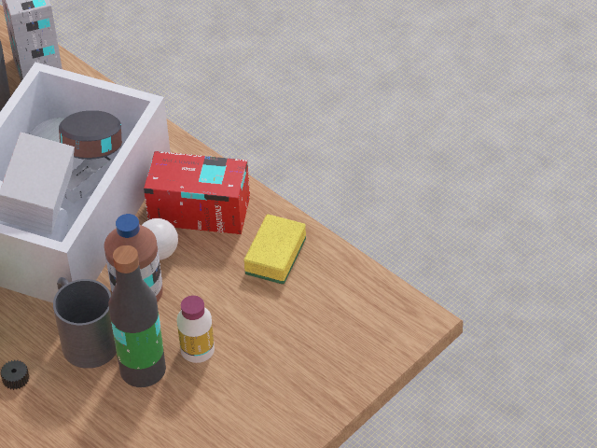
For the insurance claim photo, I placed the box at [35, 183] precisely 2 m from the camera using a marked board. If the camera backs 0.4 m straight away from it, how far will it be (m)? 2.4
